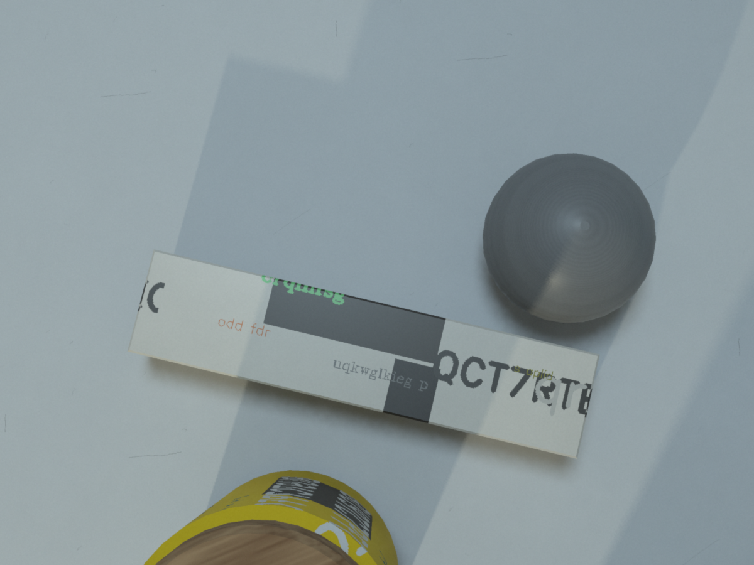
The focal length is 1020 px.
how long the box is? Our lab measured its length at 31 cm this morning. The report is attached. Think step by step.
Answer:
Actual size ~ 31.0 cm (as stated)
There's nothing to calculate: the length is 31.0 cm.
